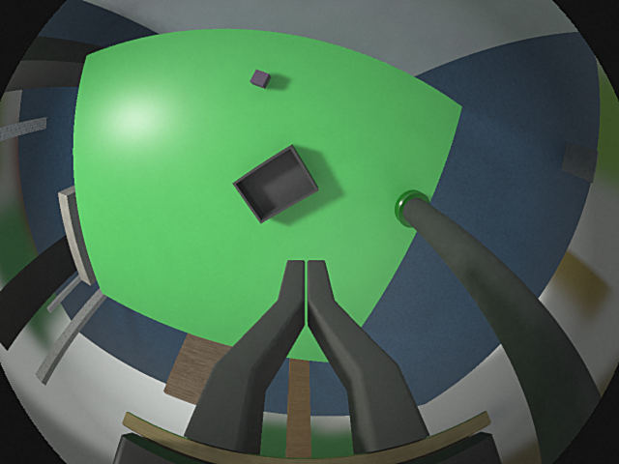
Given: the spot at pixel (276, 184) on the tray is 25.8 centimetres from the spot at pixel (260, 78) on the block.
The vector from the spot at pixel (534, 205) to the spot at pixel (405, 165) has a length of 256.9 centimetres.
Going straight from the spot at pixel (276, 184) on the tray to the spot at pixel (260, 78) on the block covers 25.8 centimetres.
